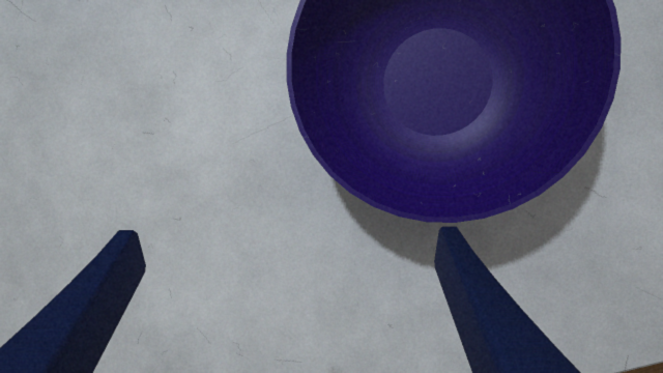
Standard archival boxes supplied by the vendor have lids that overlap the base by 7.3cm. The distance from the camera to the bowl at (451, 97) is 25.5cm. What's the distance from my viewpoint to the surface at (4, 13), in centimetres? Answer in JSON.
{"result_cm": 31}
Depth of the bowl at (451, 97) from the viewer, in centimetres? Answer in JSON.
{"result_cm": 25.5}
